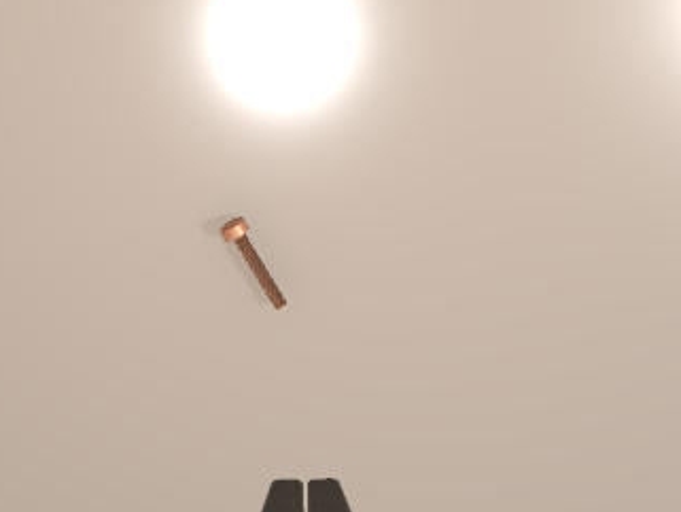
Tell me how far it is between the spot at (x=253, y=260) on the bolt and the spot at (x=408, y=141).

Approx. 66 mm

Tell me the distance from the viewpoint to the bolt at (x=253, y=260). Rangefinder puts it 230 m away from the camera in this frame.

It looks closer to 232 mm, so I'd double-check that 230 m.

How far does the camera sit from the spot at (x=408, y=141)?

Approx. 226 mm

